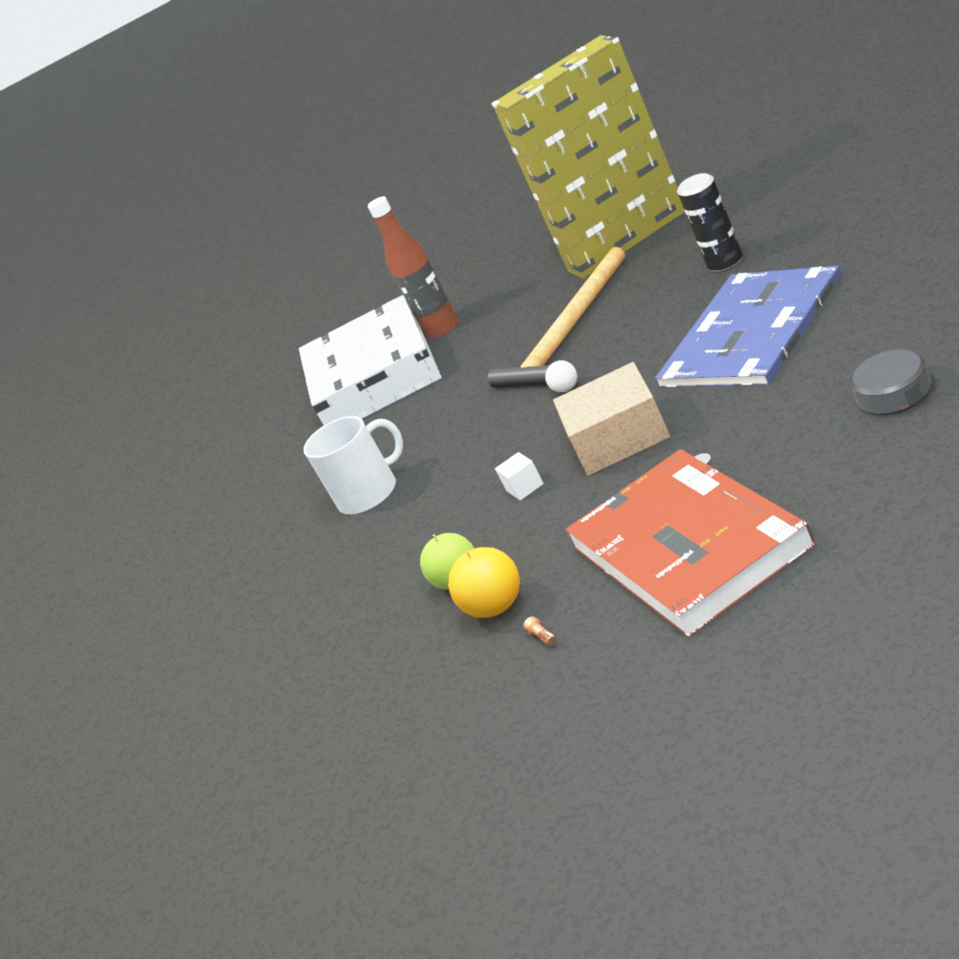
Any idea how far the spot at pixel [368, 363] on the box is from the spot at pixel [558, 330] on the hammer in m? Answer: about 0.3 metres
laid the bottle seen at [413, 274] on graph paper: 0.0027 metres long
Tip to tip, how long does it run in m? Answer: That 0.0027 metres doesn't fit this picture. I'd estimate 0.24 metres.
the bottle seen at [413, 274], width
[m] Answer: about 0.06 metres
